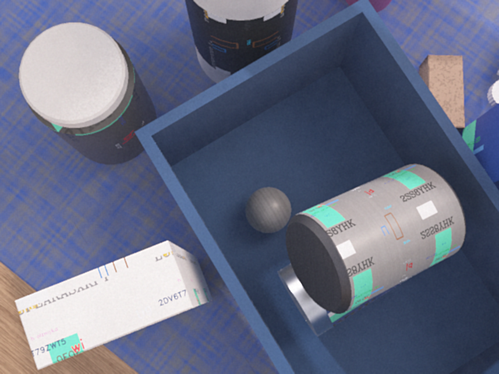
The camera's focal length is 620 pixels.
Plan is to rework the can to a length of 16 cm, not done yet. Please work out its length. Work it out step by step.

Distance ≈ 43.9 cm
Endpoints: (296, 275), (456, 195)
Size in pixels = √((456 - 296)² + (275 - 195)²) = 179 px
Physical size = distance × size in pixels / focal length = 43.9 × 179 / 620 = 12.7 cm
